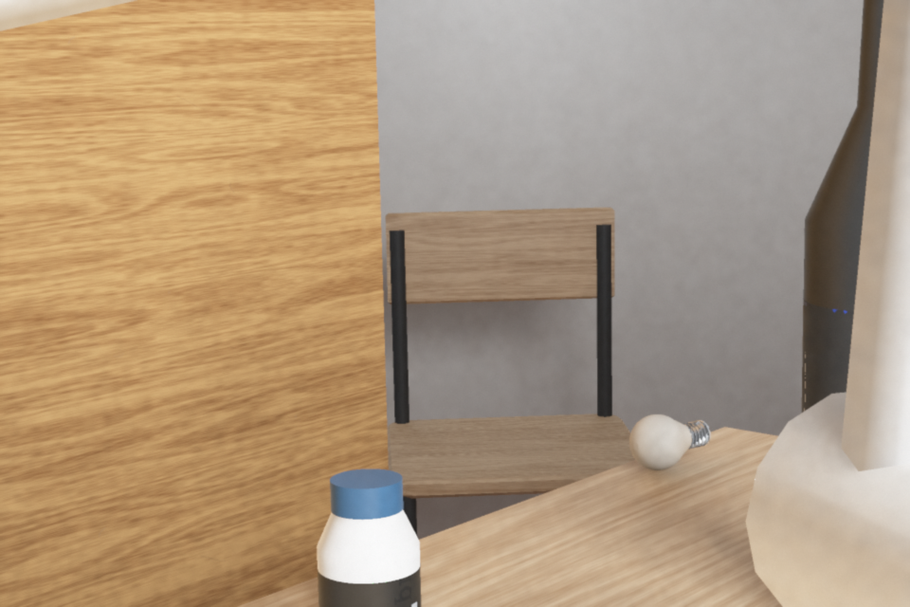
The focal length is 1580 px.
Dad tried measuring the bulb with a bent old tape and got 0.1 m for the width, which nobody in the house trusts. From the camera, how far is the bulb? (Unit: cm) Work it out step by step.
True size ~ 3.0 cm
Edges: (670, 417), (670, 467)
Apparent size = 467 - 417 = 50 px
Depth = focal length * true size / apparent size = 1580 * 3.0 / 50 = 94.8 cm
